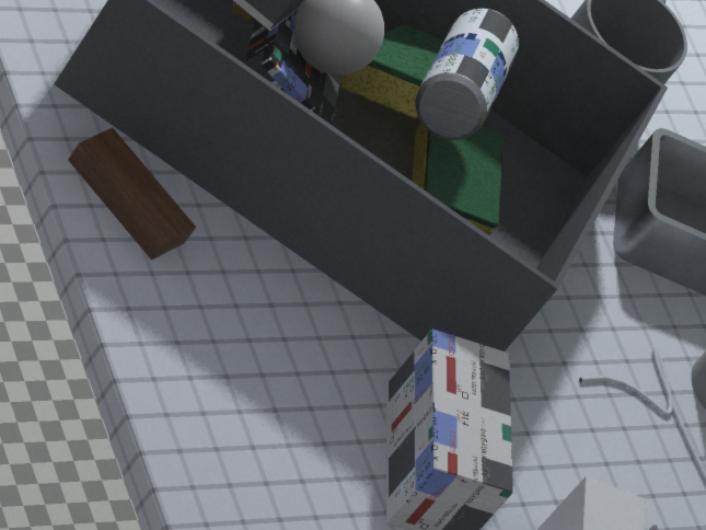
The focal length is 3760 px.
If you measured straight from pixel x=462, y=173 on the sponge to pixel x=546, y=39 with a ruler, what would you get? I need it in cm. 13 cm
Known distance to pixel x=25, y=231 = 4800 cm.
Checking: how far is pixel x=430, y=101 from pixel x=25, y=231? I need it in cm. 111 cm
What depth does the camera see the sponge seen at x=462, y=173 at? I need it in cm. 284 cm
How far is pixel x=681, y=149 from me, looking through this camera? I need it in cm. 295 cm
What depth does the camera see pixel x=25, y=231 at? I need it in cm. I think there's been a mix-up: it looks like 377 cm, not 4800 cm.
